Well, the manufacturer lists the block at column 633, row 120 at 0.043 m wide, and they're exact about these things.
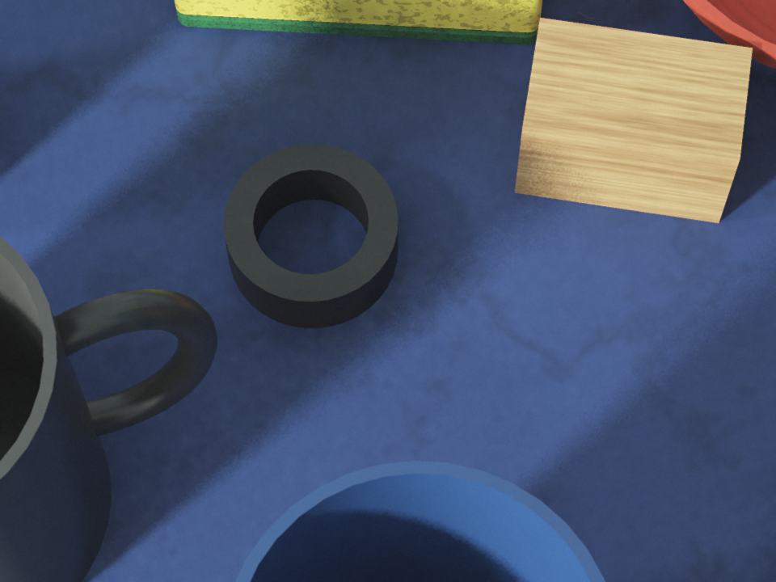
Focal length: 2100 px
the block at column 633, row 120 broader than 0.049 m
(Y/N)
N

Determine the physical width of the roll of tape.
0.035 m

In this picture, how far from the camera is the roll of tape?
0.435 m

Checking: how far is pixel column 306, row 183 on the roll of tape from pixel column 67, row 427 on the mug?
0.094 m

